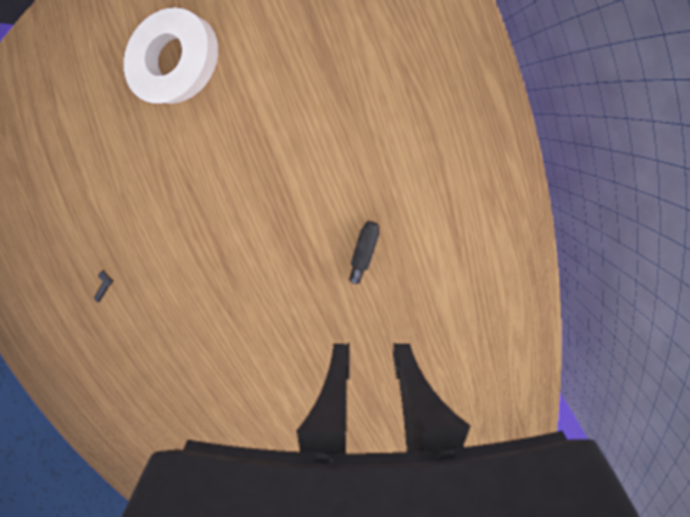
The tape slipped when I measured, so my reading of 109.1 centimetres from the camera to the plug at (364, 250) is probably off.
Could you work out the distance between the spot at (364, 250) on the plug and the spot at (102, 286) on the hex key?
They're about 24.5 centimetres apart.
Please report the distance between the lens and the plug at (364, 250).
Close to 24.2 centimetres.
